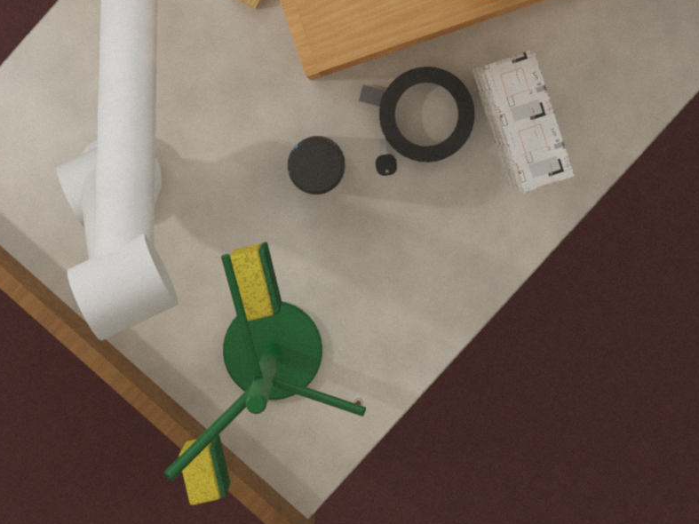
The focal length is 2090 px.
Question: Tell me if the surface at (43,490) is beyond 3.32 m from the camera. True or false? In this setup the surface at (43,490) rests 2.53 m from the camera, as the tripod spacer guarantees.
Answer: False

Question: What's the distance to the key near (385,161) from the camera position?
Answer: 1.93 m

